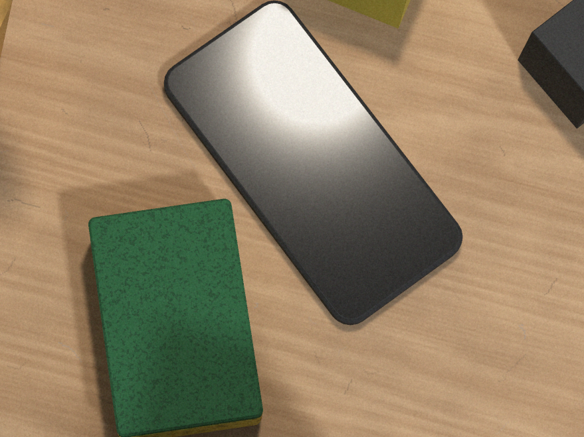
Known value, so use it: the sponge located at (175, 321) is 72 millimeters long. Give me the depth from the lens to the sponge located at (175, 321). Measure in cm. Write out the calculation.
True size = 7.2 cm (your figure)
Edge pixels: (158, 207), (191, 434)
Apparent size = sqrt((191 - 158)^2 + (434 - 207)^2) = 229 px
Focal length ≈ 1970 px
Distance = focal length * true size / apparent size = 1970 * 7.2 / 229 = 61.9 cm
